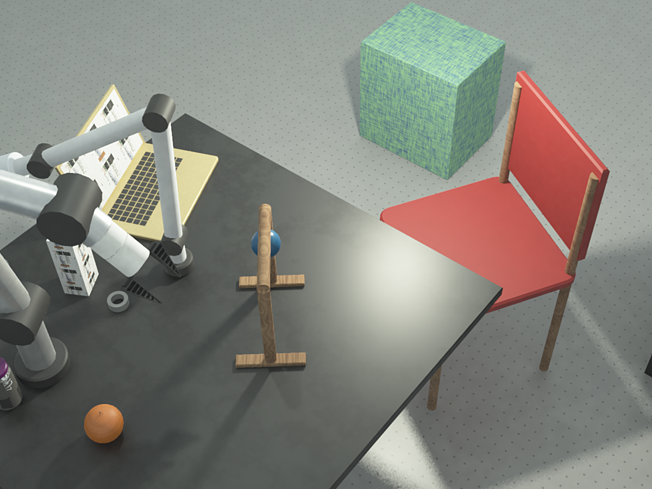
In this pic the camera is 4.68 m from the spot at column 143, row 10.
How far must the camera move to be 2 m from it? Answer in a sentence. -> That comes to 2.68 m.
